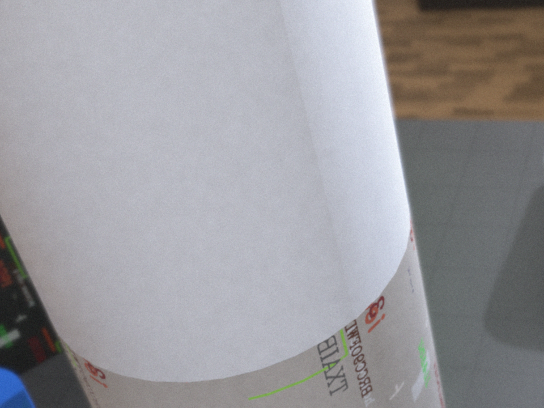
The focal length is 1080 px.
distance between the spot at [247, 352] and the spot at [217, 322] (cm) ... 1.1
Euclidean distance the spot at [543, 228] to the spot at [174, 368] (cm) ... 28.1
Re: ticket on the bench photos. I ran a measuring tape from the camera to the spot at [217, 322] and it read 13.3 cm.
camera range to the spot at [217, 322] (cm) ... 13.3
